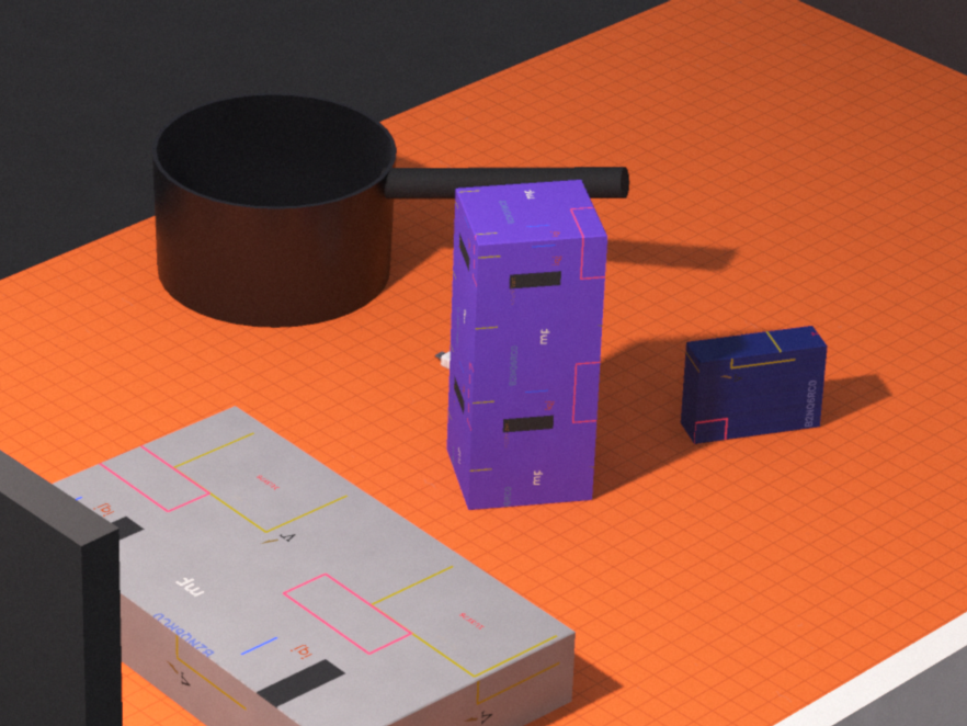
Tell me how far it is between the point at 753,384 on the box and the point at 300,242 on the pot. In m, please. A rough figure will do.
Approx. 0.3 m
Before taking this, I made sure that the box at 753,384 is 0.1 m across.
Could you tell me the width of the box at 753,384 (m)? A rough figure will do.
0.1 m
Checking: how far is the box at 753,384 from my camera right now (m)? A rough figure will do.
Approx. 2.6 m
